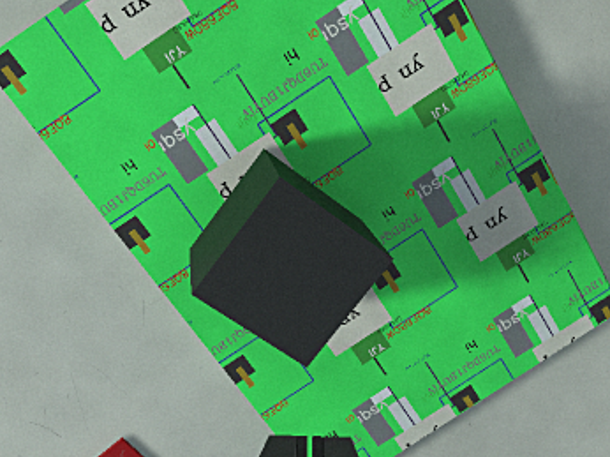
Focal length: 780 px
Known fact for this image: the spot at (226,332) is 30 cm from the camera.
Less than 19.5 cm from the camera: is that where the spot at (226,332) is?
nope

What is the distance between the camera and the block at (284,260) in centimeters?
24.6 cm from the camera.

